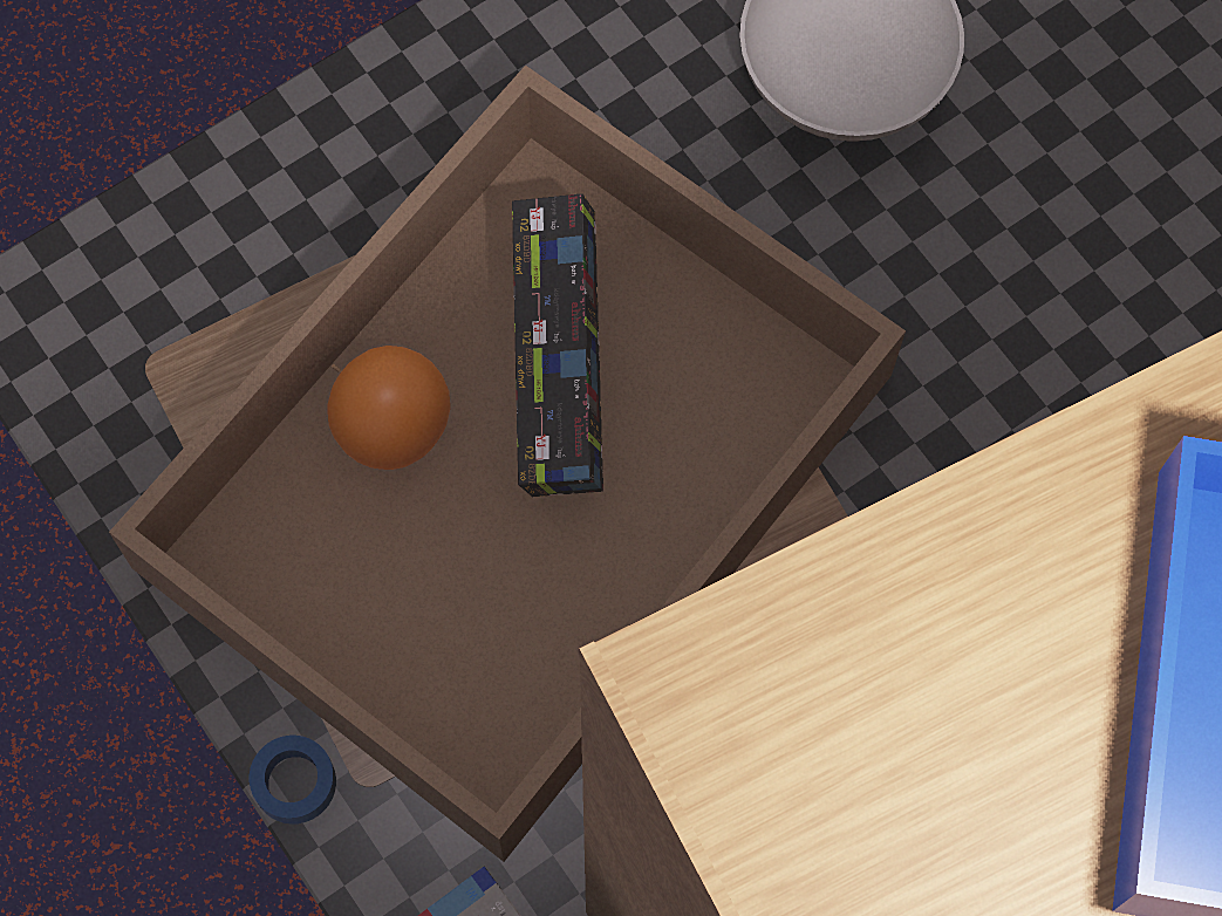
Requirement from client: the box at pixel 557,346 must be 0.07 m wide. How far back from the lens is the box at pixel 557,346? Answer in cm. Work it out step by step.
Actual size ≈ 5.1 cm
Edge pixels: (516, 346), (598, 343)
Apparent size = √((598 − 516)² + (346 − 343)²) = 82 px
Focal length ≈ 2380 px
Distance = focal length × actual size ÷ apparent size = 2380 × 5.1 ÷ 82 = 148.0 cm
